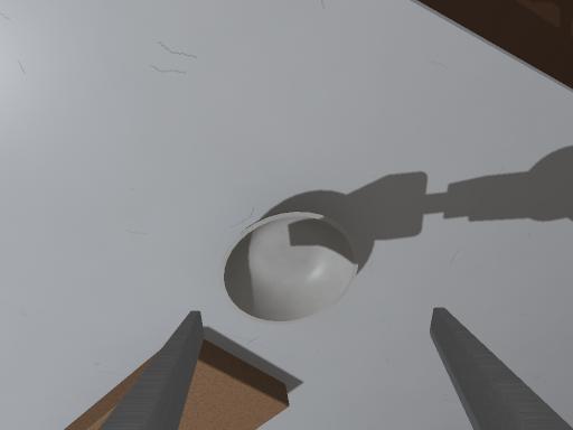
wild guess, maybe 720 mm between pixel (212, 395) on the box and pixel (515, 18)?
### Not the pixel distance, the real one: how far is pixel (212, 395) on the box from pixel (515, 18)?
1251 mm

